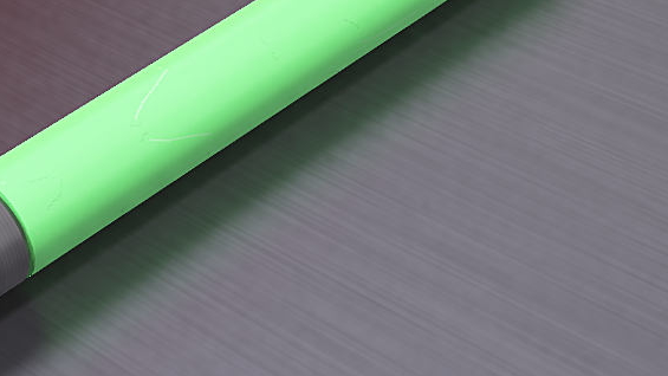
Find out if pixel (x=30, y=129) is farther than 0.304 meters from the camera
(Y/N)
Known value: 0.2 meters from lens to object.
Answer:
N
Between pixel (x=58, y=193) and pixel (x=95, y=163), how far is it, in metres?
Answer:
0.005
